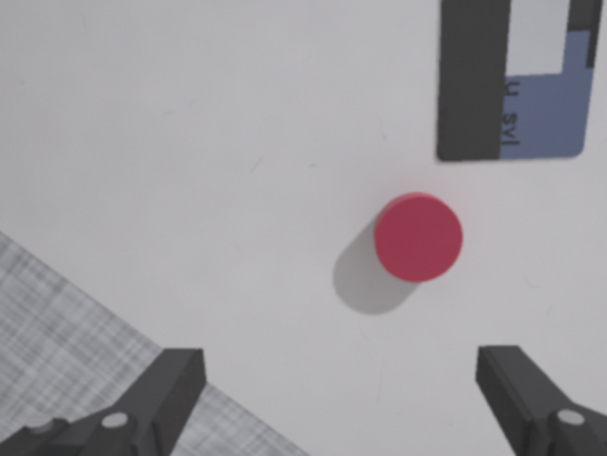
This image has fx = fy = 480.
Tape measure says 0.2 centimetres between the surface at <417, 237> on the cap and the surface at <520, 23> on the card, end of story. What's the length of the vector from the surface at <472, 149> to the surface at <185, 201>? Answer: 11.3 centimetres
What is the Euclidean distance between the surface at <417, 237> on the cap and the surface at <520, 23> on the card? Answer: 0.2 centimetres can't be right. It looks like about 8 centimetres.
